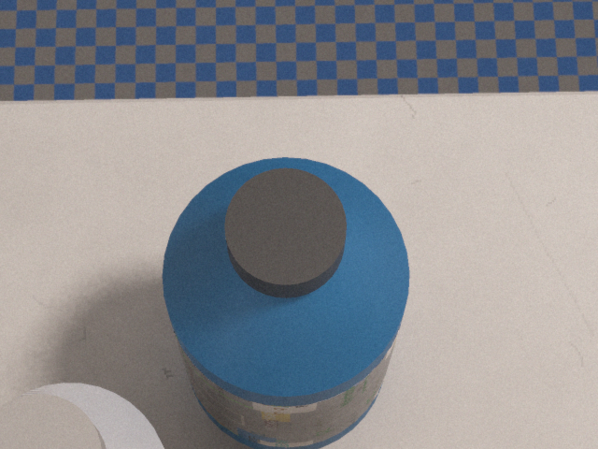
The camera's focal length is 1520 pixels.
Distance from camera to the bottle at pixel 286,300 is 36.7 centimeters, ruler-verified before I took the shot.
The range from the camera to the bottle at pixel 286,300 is 36.7 centimeters.
